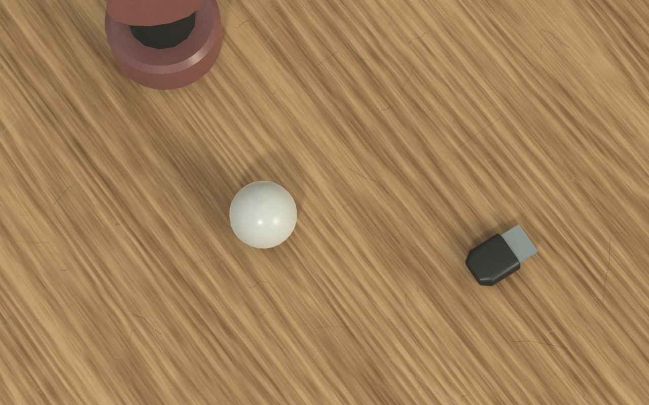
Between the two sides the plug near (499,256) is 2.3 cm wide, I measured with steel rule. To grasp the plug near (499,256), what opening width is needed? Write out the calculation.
Actual size ≈ 2.3 cm, as given
There's nothing to calculate: the width is 2.3 cm.
